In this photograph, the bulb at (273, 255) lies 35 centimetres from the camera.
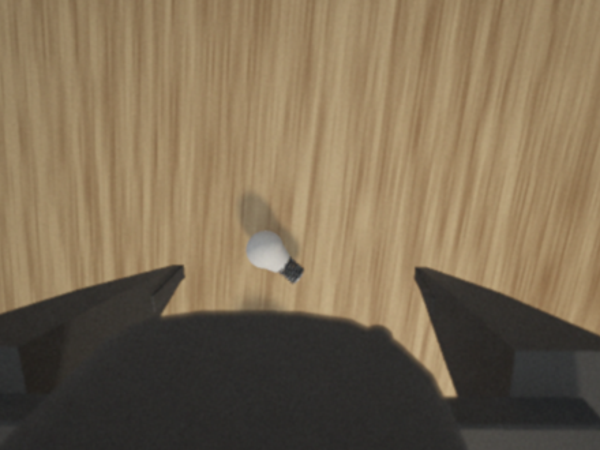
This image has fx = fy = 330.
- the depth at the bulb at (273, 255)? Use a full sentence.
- The bulb at (273, 255) has a depth from the camera of 35 centimetres.
